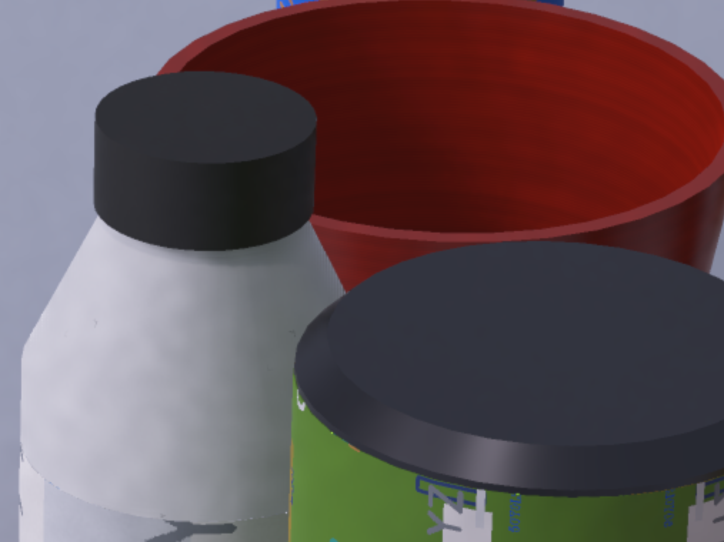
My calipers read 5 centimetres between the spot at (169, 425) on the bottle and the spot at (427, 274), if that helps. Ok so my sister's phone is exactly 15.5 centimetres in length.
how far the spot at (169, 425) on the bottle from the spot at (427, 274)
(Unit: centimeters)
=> 5 cm.
